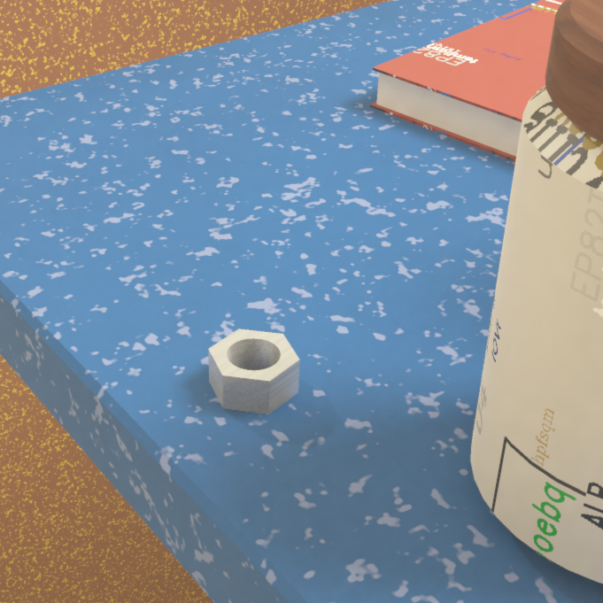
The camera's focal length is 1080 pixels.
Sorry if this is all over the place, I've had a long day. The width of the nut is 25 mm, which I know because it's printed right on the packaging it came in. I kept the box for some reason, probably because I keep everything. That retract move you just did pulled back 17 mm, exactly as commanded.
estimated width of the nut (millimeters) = 25
